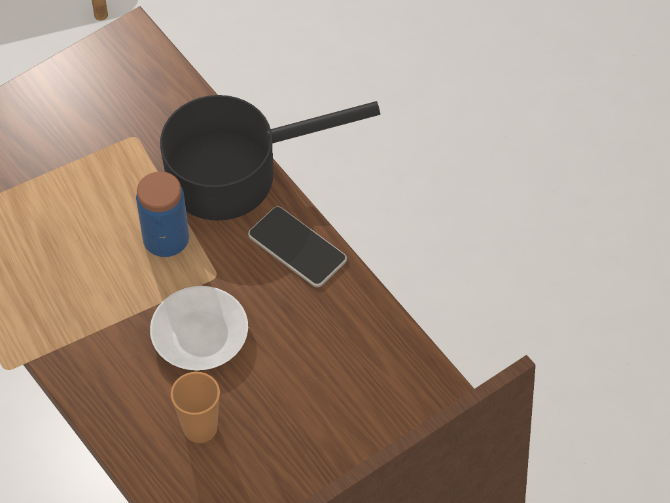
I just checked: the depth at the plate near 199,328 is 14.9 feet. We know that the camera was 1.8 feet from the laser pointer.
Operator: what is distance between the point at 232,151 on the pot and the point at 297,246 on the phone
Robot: Roughly 0.8 feet
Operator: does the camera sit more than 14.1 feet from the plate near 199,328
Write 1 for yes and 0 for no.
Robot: 1
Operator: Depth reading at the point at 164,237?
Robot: Roughly 15 feet
